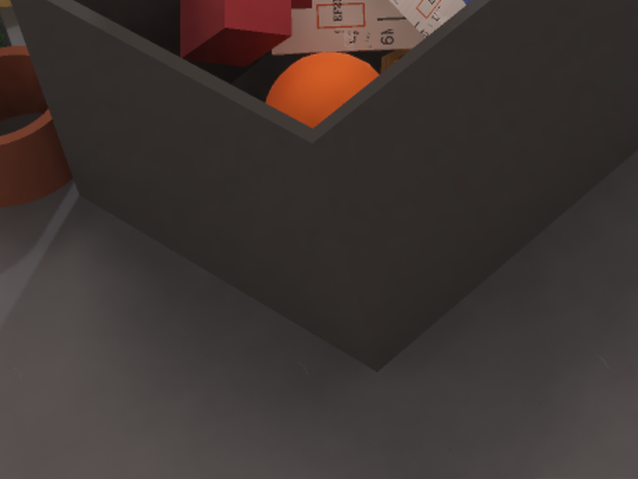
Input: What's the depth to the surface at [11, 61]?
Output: 2 m
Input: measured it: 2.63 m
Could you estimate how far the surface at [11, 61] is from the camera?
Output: 2.63 m
